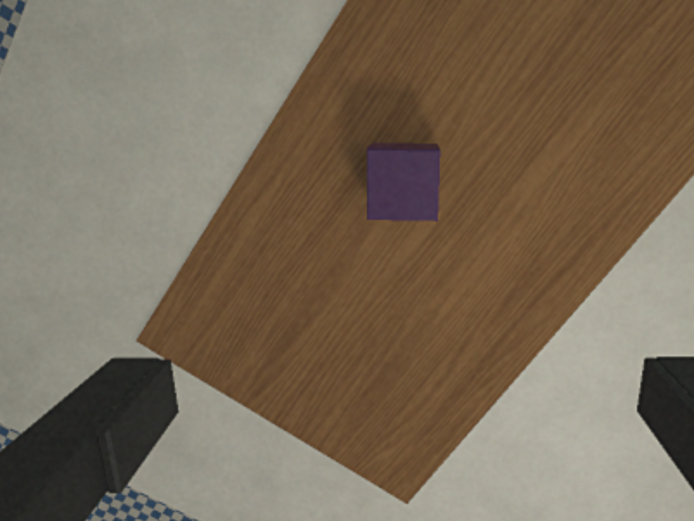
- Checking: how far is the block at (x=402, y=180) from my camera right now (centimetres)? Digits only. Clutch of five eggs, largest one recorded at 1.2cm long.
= 34.6
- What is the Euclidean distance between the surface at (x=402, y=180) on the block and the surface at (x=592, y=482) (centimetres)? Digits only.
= 35.6
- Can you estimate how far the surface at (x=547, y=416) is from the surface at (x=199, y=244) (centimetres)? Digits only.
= 34.9
